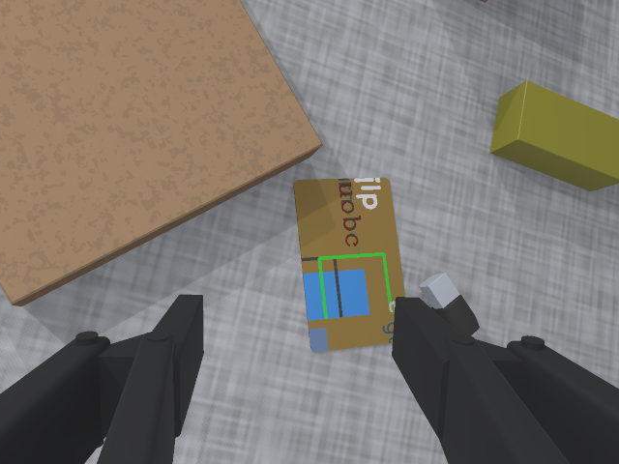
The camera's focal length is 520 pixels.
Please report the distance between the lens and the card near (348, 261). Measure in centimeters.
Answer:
approx. 26.4 cm
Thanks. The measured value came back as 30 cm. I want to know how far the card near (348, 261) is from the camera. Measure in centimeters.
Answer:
30 cm
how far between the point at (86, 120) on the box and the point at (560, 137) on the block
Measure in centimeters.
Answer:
approx. 27.8 cm
